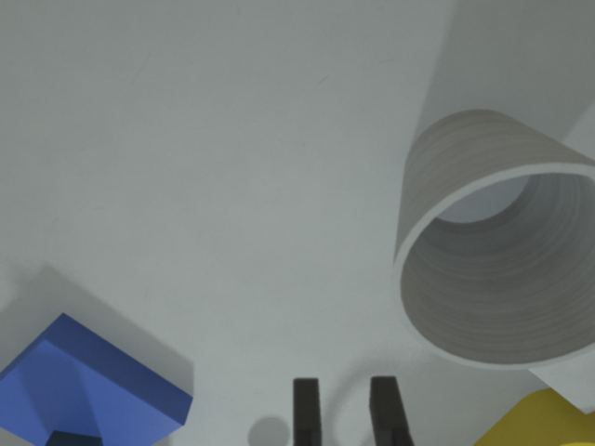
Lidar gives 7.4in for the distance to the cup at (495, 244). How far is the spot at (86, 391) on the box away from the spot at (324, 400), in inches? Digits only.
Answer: 5.4
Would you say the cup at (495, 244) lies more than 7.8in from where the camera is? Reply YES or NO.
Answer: NO
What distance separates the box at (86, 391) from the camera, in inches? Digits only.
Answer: 10.3
